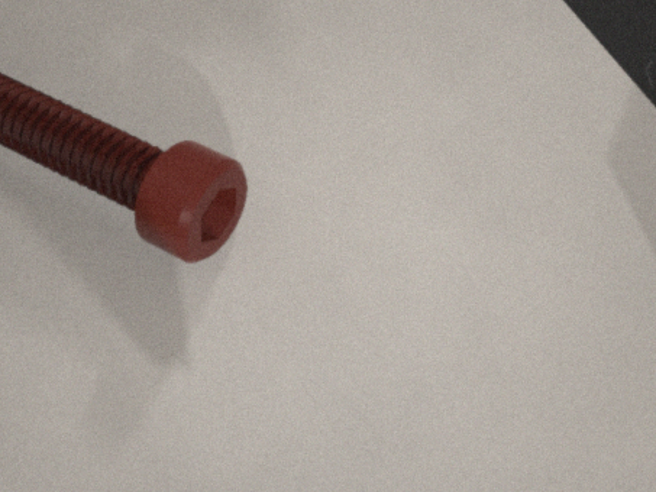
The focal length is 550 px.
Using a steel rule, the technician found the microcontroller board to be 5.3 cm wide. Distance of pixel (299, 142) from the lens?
About 14 cm

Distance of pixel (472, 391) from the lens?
About 11.5 cm

